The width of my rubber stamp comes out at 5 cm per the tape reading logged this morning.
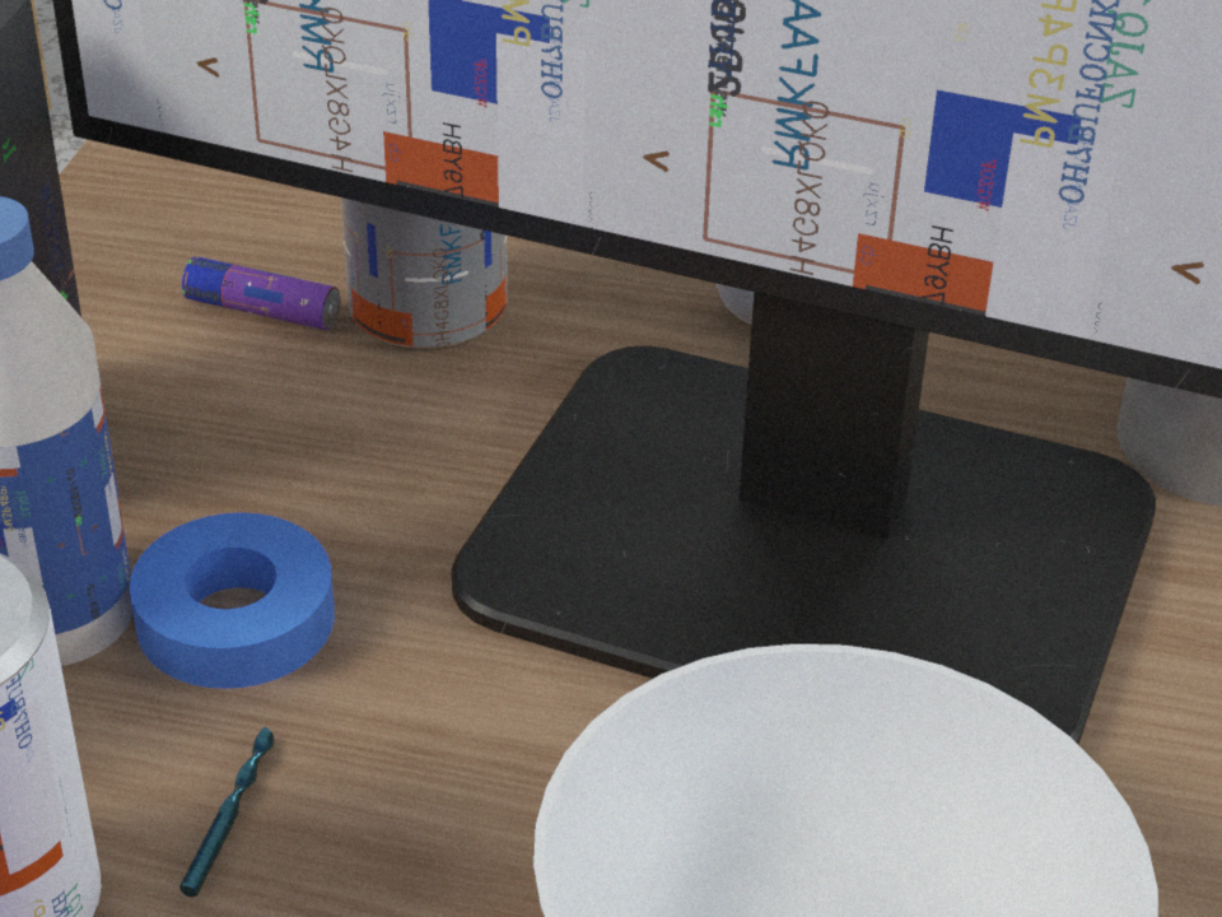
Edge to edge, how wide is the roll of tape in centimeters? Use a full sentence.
The true width of the roll of tape is 6.9 cm.

